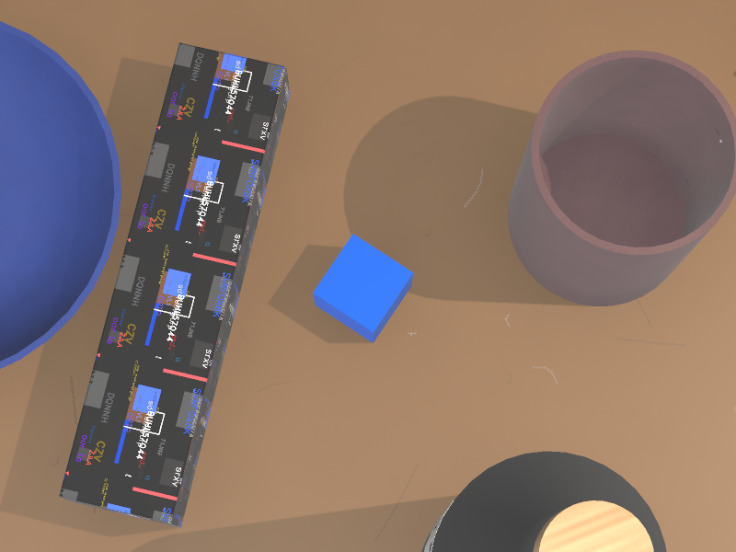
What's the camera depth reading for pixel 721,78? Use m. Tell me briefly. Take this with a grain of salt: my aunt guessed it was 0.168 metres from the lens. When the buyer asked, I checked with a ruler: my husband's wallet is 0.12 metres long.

Maybe 0.788 metres.

